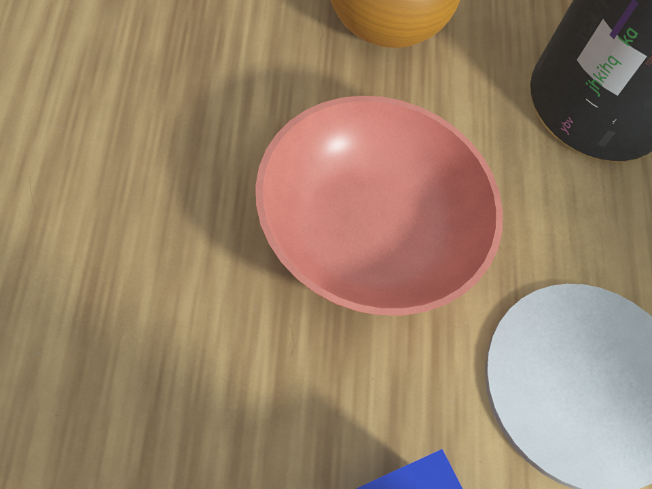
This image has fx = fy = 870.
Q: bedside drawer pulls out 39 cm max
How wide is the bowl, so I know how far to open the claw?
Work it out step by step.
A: Depth ≈ 36.8 cm
Opposite edges: (266, 149), (491, 262)
Apparent span = √((491 - 266)² + (262 - 149)²) = 252 px
Actual span = depth · apparent span / focal length = 36.8 · 252 / 870 = 10.7 cm
